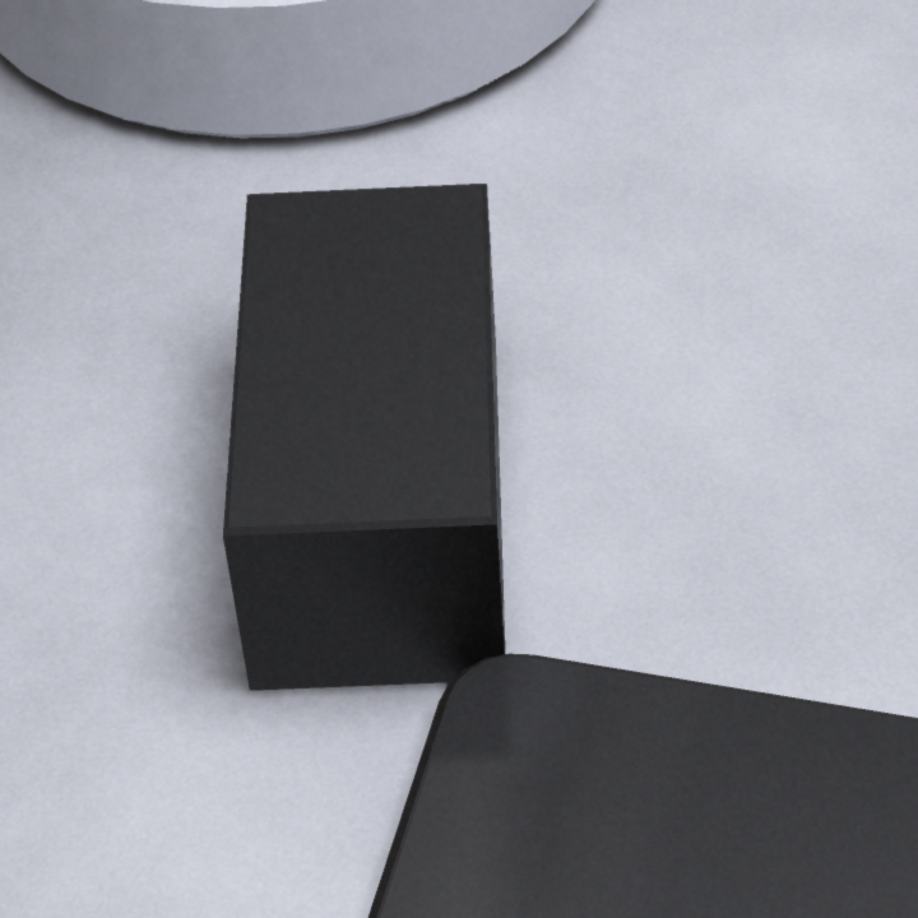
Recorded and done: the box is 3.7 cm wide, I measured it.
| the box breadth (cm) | 3.7 |
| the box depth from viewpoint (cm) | 35.2 |
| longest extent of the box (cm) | 7.7 |
